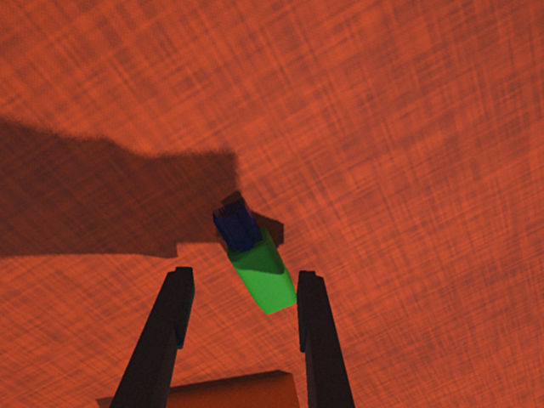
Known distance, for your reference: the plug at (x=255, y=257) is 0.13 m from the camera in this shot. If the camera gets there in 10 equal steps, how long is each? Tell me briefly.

That would be 0.013 m.

